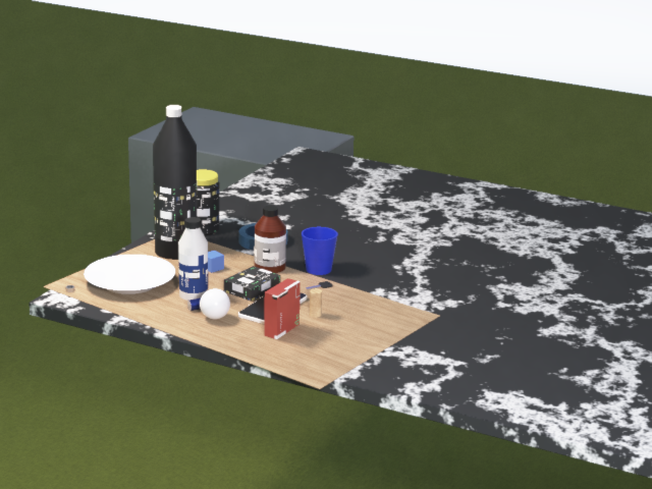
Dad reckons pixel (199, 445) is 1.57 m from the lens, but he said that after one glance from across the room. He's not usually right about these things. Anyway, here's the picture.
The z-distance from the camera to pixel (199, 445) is 3.97 m.
